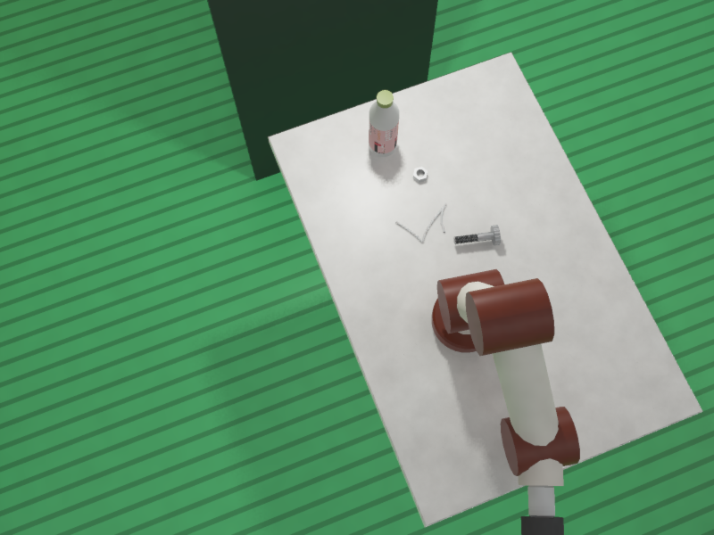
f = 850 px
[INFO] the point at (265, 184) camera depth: 2.63 m
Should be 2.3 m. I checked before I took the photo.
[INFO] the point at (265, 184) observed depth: 2.3 m
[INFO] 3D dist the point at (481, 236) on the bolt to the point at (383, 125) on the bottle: 0.24 m
